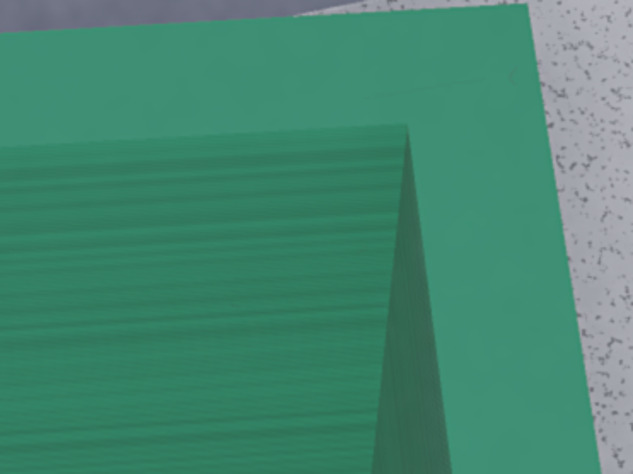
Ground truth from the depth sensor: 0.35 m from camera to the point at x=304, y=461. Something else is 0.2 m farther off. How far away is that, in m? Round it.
0.55 m.
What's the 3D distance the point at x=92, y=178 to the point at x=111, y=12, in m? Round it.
0.77 m.
